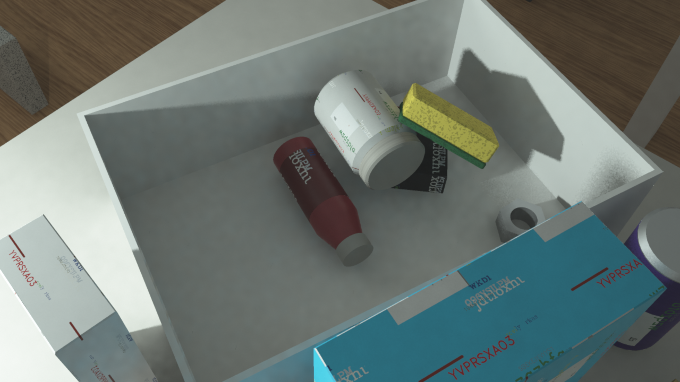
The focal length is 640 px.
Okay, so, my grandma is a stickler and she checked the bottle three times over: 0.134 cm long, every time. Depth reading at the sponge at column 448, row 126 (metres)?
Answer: 0.542 m.
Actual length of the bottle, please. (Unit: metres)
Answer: I think there's been a mix-up: it looks like 0.134 m, not 0.134 cm.
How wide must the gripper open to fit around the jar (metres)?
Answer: 0.064 m.
